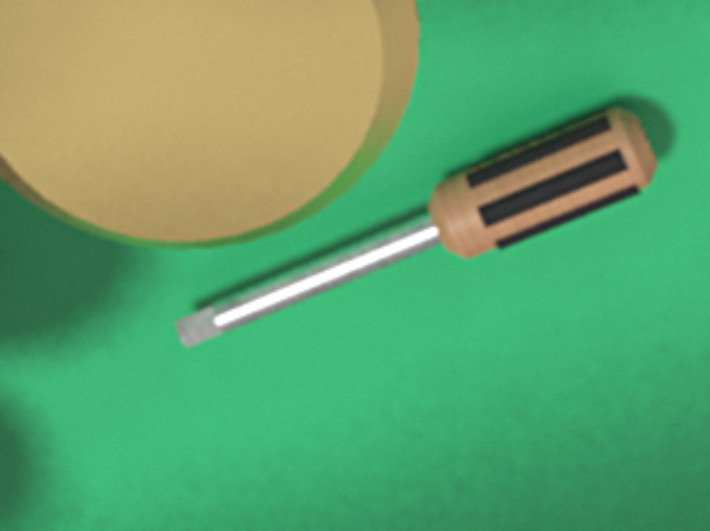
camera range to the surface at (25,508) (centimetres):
39
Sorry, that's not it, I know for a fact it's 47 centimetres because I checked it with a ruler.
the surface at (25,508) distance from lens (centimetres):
47
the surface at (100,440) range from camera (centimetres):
45
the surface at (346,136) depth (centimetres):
21
